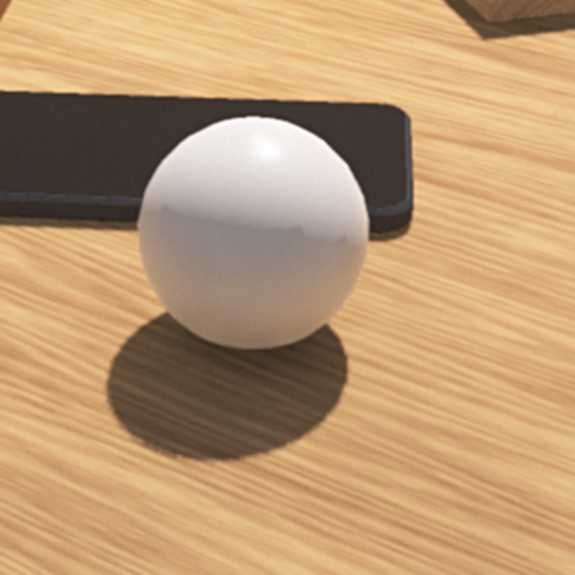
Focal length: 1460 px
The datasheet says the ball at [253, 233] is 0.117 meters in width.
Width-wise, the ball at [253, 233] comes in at 0.117 meters.
